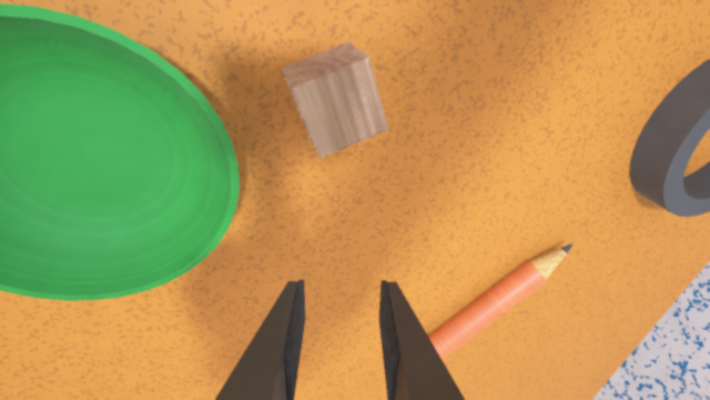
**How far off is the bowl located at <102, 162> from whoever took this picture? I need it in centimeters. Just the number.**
14.8

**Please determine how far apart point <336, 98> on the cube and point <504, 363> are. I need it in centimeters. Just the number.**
31.1

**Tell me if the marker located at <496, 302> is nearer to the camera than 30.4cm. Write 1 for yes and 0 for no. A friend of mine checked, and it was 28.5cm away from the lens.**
1

